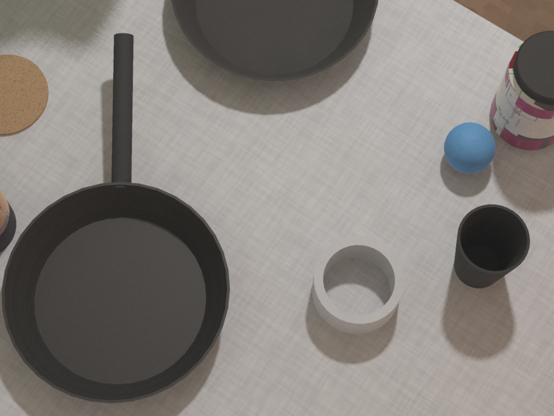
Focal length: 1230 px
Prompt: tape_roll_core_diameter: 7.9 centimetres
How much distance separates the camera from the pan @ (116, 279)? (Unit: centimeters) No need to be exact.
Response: Approximately 134 centimetres

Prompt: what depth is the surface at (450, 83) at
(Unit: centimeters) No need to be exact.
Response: Approximately 142 centimetres

